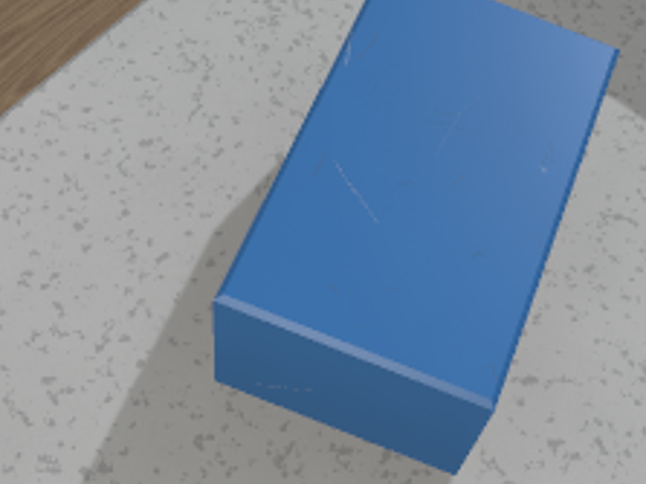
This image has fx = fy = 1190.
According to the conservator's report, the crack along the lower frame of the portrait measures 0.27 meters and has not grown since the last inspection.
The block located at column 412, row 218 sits 0.21 meters from the camera.
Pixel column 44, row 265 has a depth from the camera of 0.24 meters.
